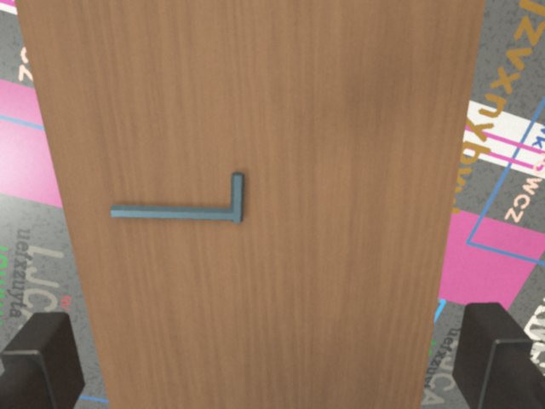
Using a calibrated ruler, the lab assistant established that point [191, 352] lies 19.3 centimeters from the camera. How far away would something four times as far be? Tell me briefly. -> That comes to 77.2 centimeters.
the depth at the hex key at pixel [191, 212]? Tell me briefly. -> It's 16.1 centimeters away.
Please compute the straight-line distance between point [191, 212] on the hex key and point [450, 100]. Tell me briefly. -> 10.7 centimeters
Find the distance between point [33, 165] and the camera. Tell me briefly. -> 15.5 centimeters from the camera.
